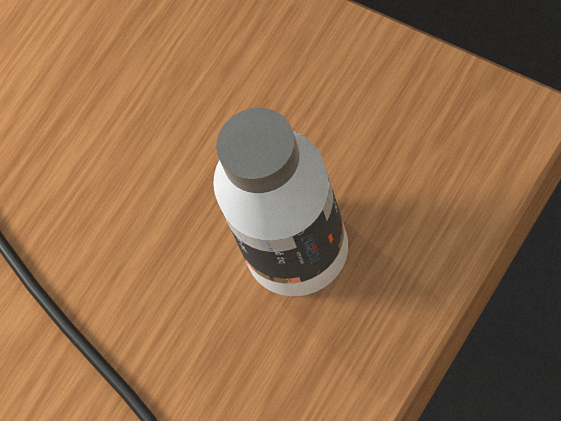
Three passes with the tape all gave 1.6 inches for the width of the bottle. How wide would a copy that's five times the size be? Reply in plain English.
It works out to 8 inches.
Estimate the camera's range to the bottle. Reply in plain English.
The camera is 24.2 inches from the bottle.
